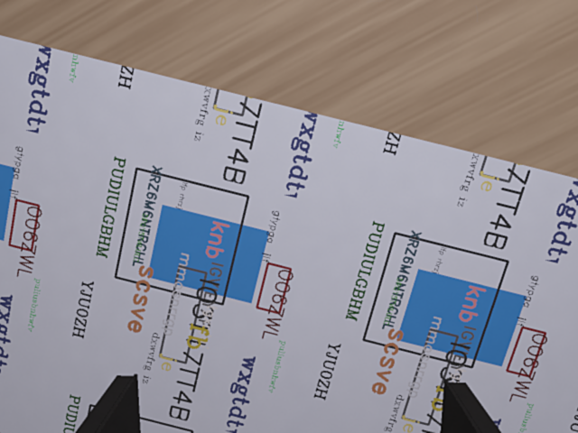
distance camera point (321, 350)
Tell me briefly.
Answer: 180 mm, roughly.
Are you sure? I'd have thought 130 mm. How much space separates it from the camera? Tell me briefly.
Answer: 180 mm.
